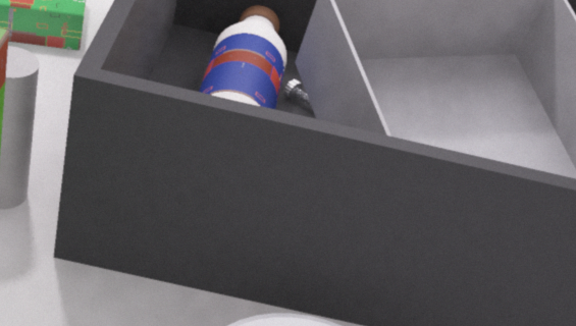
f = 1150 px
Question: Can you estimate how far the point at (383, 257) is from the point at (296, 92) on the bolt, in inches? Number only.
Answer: 9

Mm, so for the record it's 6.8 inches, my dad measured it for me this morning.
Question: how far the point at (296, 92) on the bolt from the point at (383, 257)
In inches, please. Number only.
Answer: 6.8

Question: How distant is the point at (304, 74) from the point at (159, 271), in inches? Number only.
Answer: 5.7

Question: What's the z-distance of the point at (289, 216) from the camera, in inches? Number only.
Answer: 18.2

